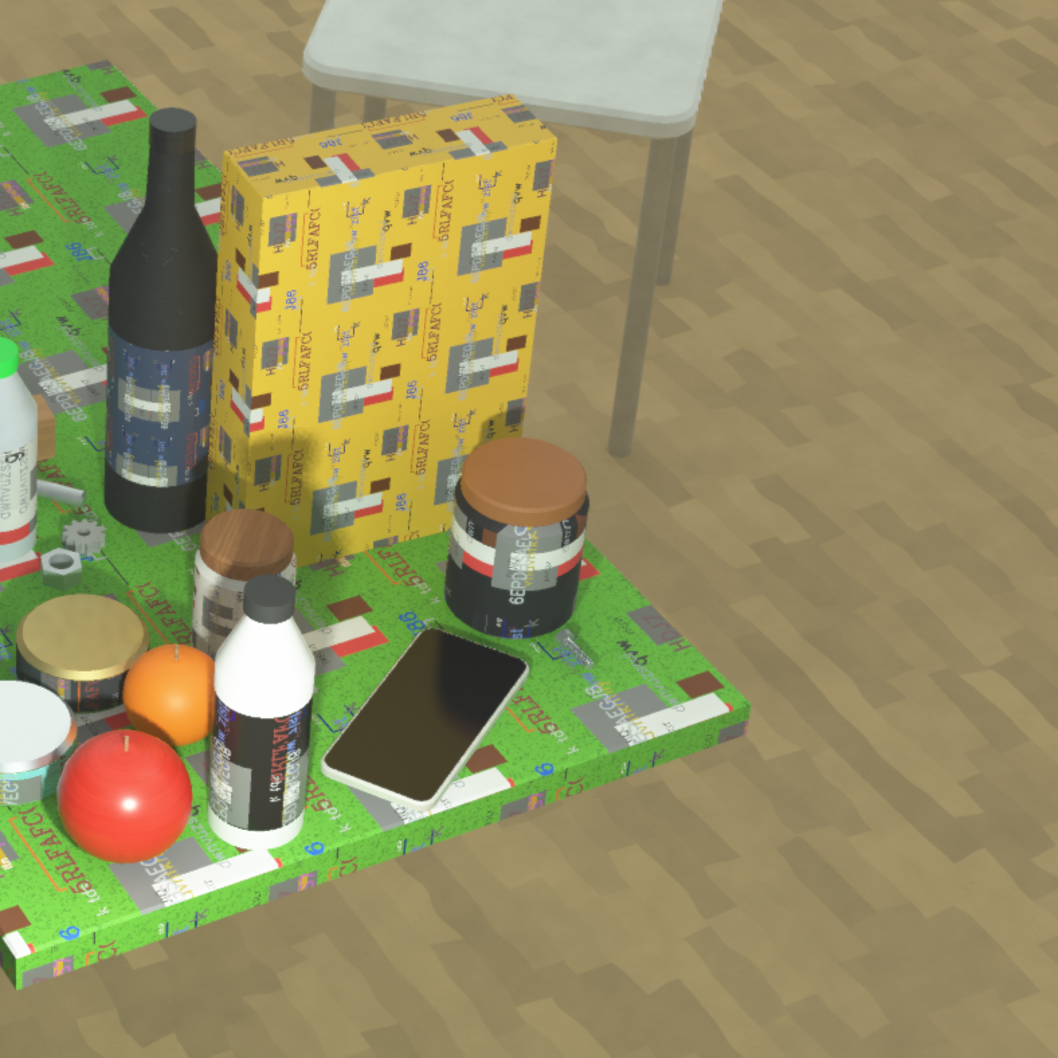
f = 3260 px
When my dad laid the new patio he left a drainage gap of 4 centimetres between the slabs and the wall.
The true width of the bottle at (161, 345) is 7 centimetres.
